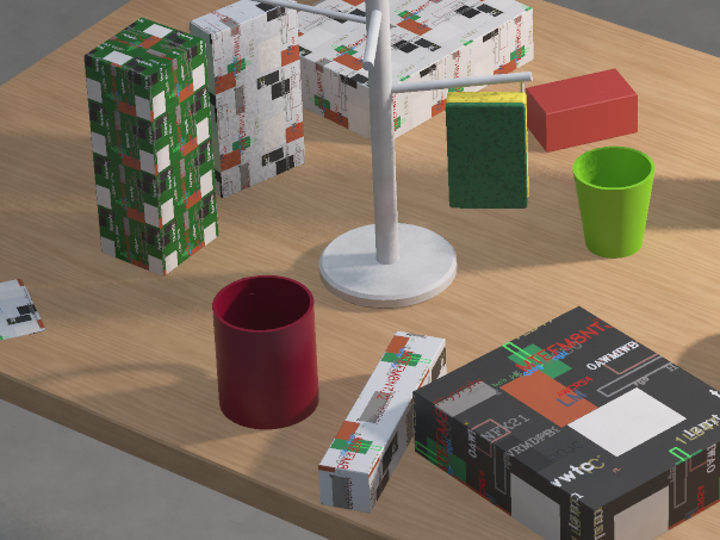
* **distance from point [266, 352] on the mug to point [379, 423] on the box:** 0.11 m
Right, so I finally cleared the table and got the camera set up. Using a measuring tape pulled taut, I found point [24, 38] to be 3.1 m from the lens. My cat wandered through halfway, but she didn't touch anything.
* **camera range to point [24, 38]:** 3.1 m
